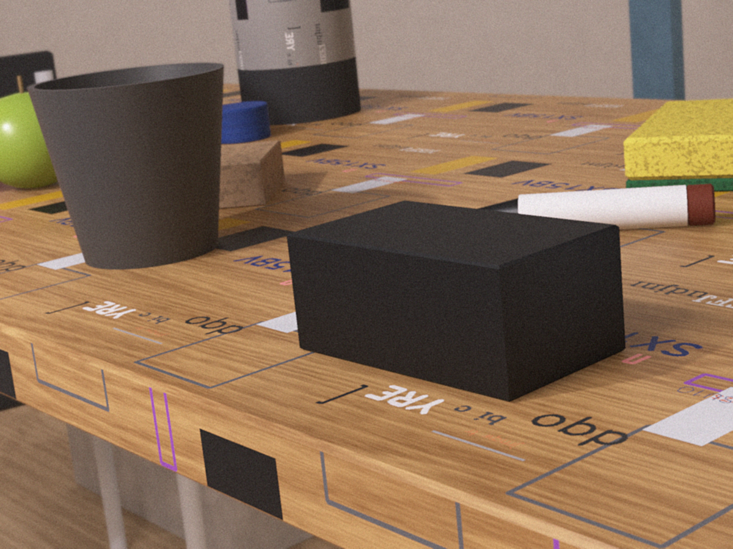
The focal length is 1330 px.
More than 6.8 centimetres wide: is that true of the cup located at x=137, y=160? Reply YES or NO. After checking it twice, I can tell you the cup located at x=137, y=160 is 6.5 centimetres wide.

NO

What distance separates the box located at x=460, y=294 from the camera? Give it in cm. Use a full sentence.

The box located at x=460, y=294 is at a depth of 34.4 centimetres.

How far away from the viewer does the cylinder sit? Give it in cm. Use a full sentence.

The range from the camera to the cylinder is 82.9 centimetres.

